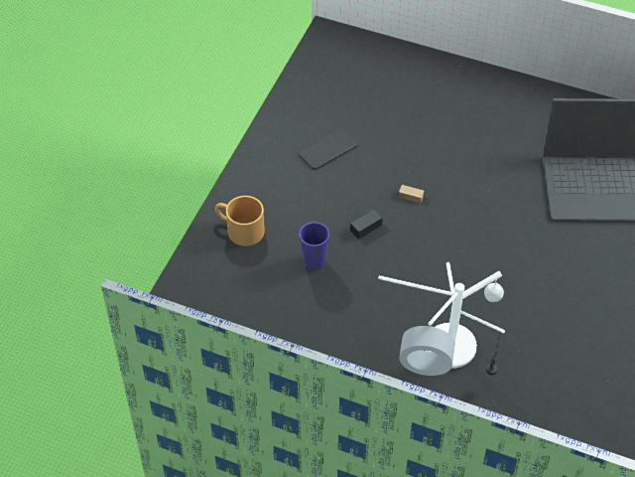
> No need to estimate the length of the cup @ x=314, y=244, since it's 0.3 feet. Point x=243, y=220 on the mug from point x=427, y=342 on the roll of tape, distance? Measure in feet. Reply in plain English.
Point x=243, y=220 on the mug and point x=427, y=342 on the roll of tape are 1.9 feet apart.
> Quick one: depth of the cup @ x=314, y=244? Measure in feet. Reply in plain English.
The z-distance from the camera to the cup @ x=314, y=244 is 7.7 feet.
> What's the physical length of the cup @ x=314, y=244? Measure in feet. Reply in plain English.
The overall length of the cup @ x=314, y=244 works out to 0.3 feet.
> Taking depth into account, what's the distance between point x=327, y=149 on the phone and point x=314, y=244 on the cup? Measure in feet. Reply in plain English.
Between point x=327, y=149 on the phone and point x=314, y=244 on the cup, the distance is 1.1 feet.
